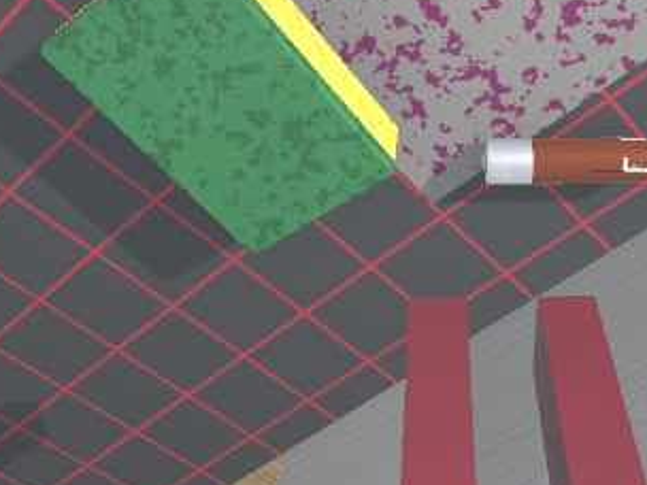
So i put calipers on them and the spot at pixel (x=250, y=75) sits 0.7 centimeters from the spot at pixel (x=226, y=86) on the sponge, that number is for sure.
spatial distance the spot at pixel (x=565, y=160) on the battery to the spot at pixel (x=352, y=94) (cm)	6.4
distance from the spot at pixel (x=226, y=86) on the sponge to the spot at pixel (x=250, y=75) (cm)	0.7
